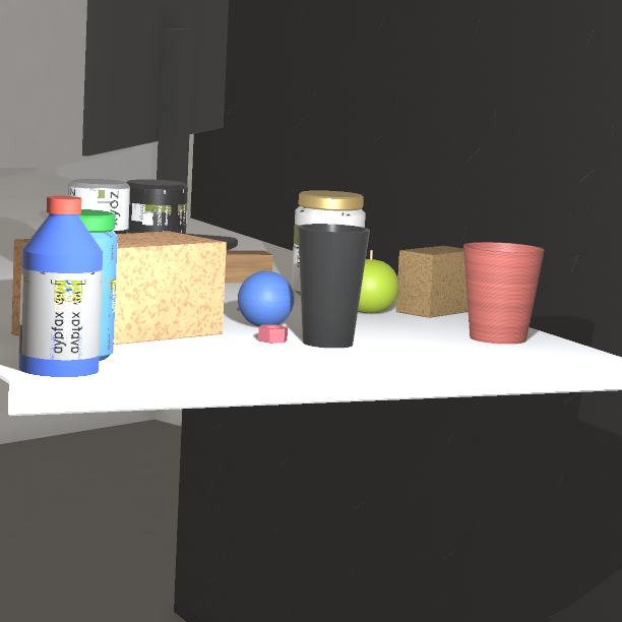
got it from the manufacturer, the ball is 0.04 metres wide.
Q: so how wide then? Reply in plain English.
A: 0.04 metres, going by the figure you gave.
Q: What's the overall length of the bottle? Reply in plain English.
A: 0.11 metres.
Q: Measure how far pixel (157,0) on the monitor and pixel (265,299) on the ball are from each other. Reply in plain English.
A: It comes to 0.46 metres.
